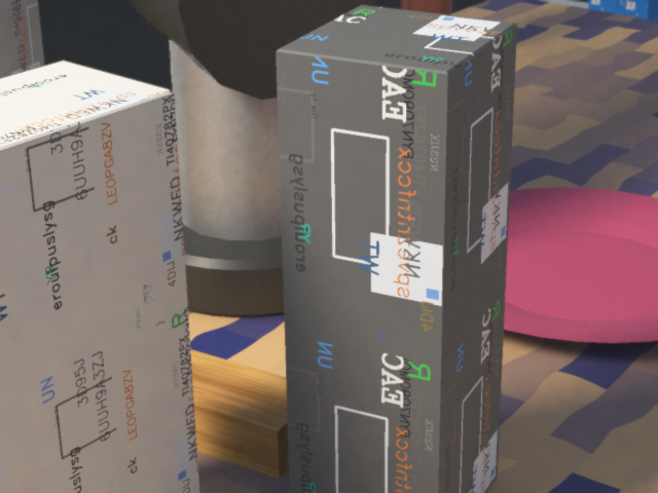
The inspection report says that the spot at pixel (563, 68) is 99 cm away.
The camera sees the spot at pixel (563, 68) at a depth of 99 cm.
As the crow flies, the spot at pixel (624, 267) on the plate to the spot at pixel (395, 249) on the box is 28 cm.
